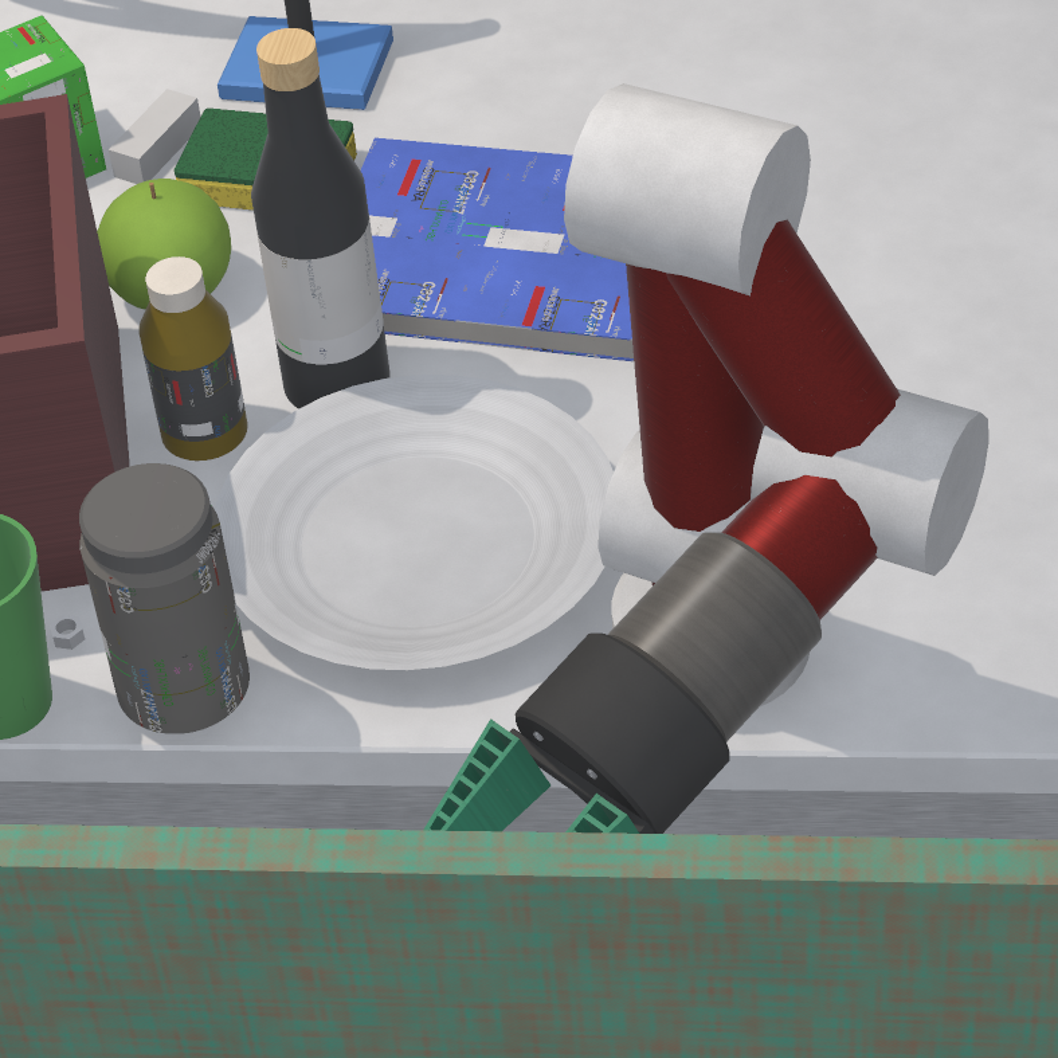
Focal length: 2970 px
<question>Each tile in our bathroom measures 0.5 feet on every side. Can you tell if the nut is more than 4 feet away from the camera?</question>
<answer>yes</answer>
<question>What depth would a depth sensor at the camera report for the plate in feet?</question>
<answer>5.1</answer>
